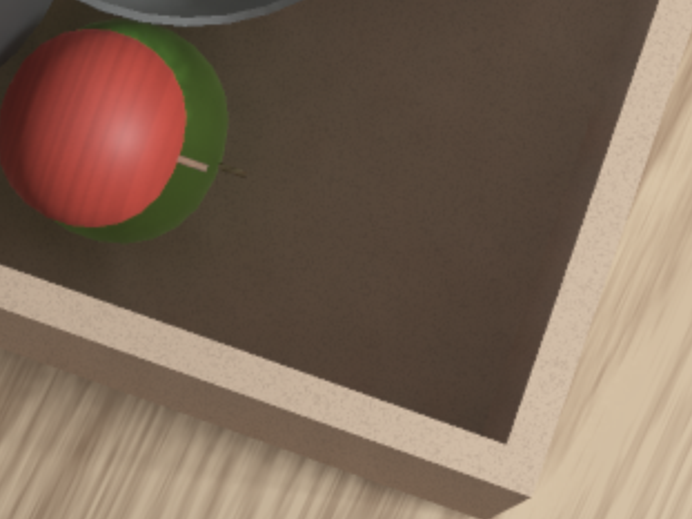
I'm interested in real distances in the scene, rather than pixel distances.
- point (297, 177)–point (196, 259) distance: 48 millimetres
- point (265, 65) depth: 1089 millimetres
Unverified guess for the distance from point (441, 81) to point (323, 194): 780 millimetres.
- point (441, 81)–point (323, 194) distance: 61 millimetres
